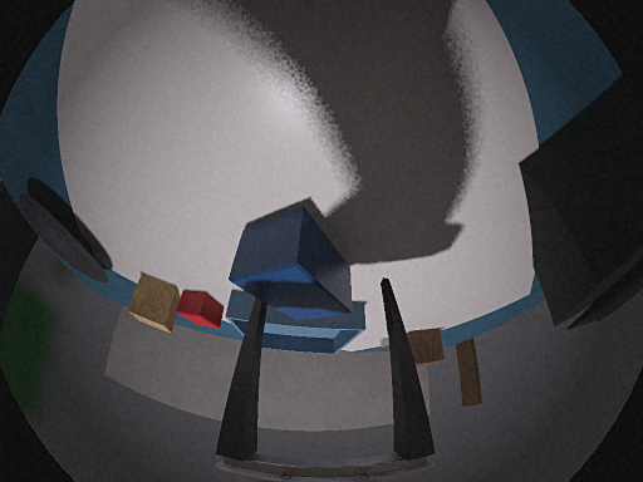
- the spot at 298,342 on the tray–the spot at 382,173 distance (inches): 11
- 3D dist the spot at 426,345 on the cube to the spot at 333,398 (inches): 14
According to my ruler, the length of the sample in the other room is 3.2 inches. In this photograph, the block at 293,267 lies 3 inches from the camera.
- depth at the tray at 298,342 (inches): 11
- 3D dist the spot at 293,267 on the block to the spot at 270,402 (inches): 20
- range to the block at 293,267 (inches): 3
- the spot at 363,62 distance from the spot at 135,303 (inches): 10
